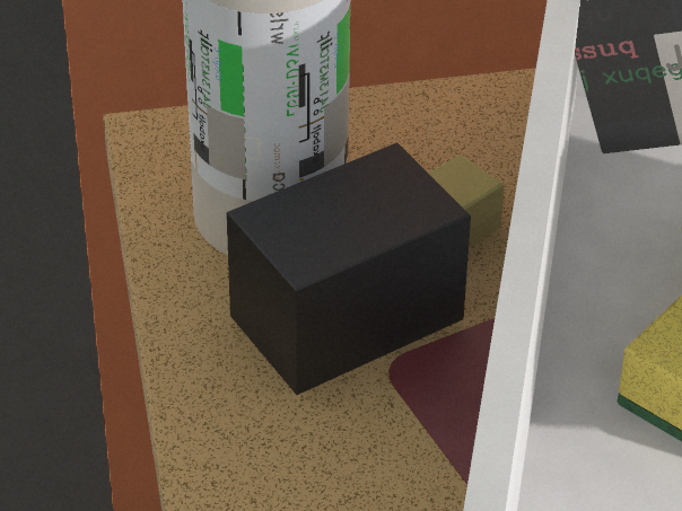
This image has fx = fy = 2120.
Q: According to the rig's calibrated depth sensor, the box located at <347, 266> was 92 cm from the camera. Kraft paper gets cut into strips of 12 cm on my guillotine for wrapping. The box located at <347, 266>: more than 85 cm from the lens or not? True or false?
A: True.
